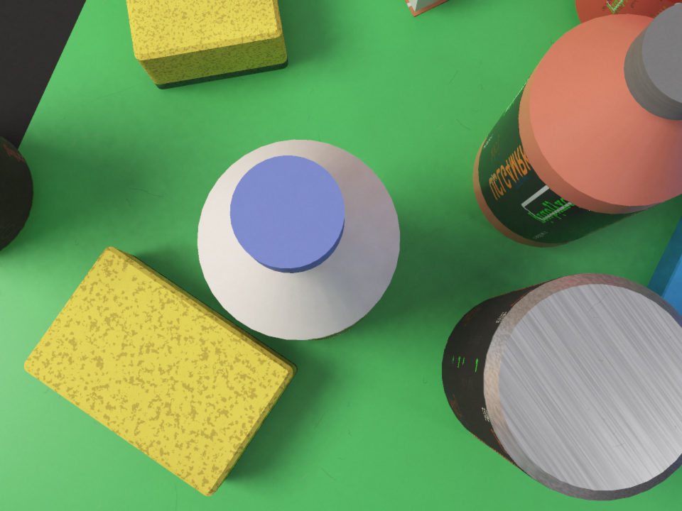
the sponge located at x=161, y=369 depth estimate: 0.308 m.
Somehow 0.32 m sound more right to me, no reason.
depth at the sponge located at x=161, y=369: 0.308 m.
